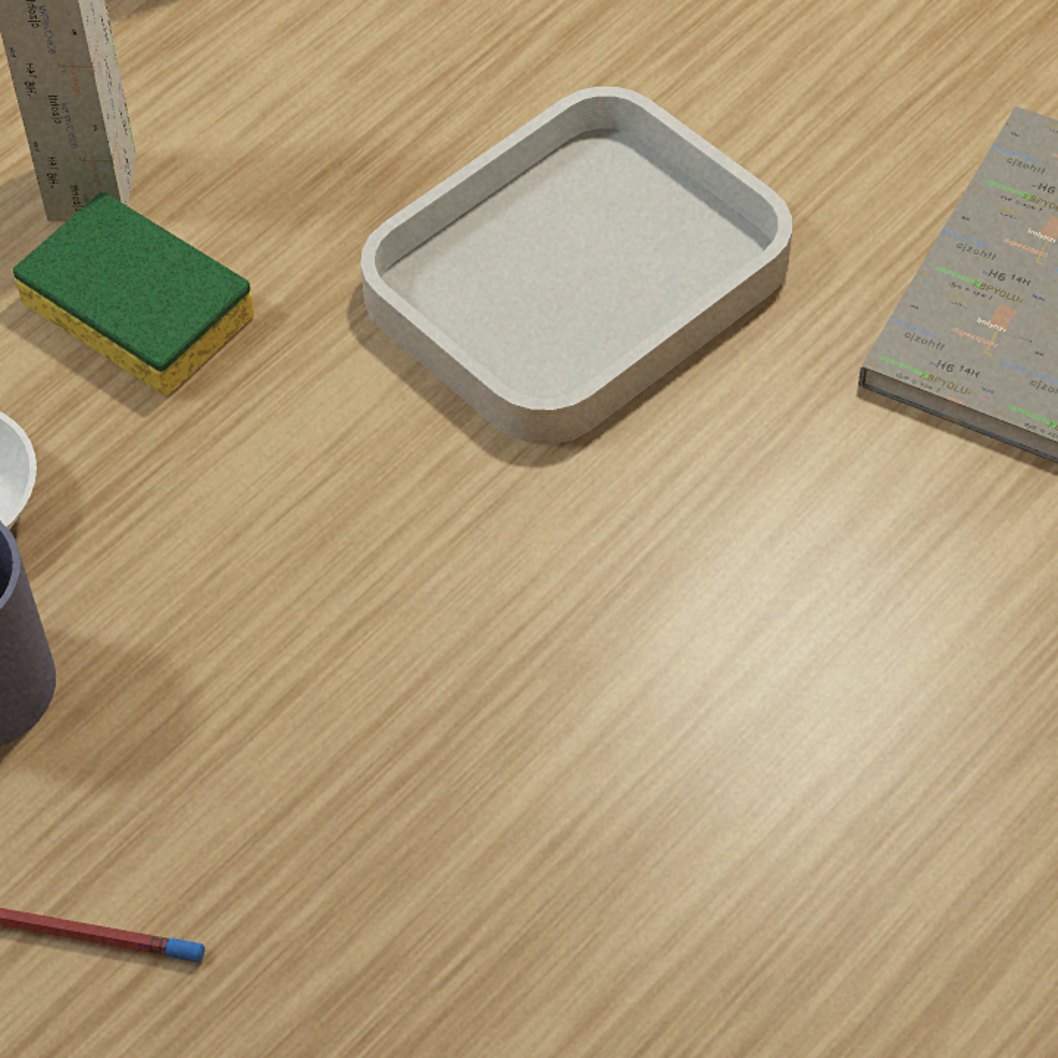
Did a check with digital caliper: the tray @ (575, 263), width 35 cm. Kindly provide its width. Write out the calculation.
Real size = 35.0 cm (given)
There's nothing to calculate: the width is 35.0 cm.
